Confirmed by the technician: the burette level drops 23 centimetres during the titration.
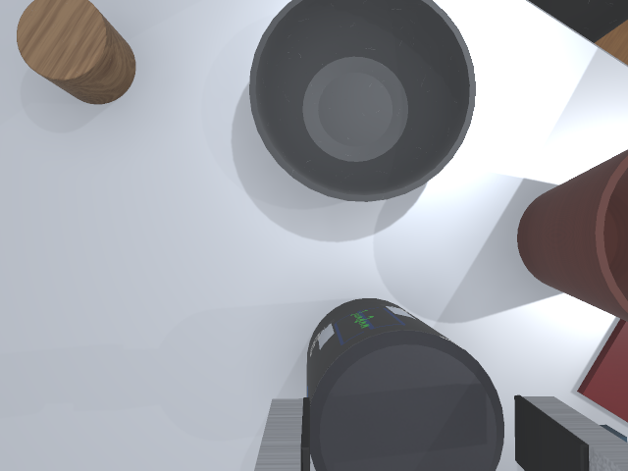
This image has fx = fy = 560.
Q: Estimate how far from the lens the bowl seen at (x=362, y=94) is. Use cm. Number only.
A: 30.2
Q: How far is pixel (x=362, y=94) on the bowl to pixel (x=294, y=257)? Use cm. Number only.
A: 9.6
